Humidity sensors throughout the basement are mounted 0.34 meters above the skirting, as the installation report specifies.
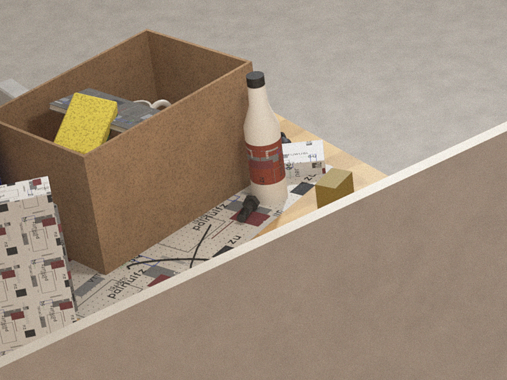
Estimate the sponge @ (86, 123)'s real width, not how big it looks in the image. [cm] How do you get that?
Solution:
Depth ~ 278.1 cm
Edges: (65, 114), (110, 132)
Size in the image = sqrt((110 - 65)**2 + (132 - 114)**2) = 48 px
Focal length ~ 1710 px
Real size = depth * size in the image / focal length = 278.1 * 48 / 1710 = 7.8 cm
